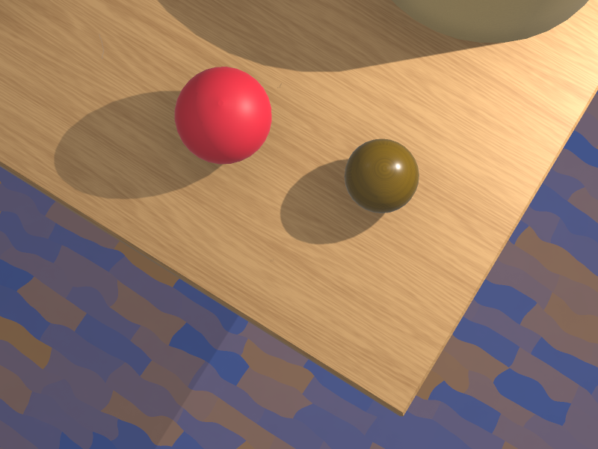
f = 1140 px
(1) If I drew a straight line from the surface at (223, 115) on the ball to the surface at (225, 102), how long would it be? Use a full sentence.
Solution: The direct distance between the surface at (223, 115) on the ball and the surface at (225, 102) works out to 0.009 m.
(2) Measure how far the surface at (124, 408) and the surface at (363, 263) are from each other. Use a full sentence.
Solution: Measured point to point, the surface at (124, 408) and the surface at (363, 263) are 0.844 m apart.
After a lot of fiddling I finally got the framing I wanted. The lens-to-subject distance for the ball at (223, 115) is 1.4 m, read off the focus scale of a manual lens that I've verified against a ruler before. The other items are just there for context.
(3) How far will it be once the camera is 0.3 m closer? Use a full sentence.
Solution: That comes to 1.1 m.
